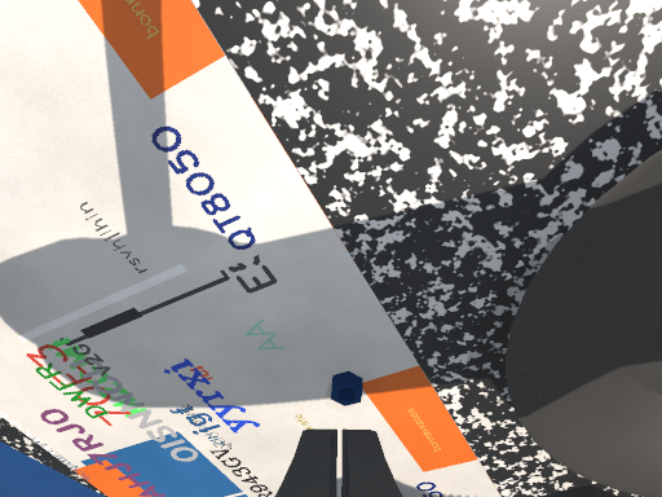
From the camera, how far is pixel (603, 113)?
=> The depth is 0.149 metres.
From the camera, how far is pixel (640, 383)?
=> Pixel (640, 383) sits about 0.205 metres away.
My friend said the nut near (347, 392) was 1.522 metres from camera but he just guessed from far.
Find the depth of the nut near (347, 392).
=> The nut near (347, 392) sits about 0.222 metres away.
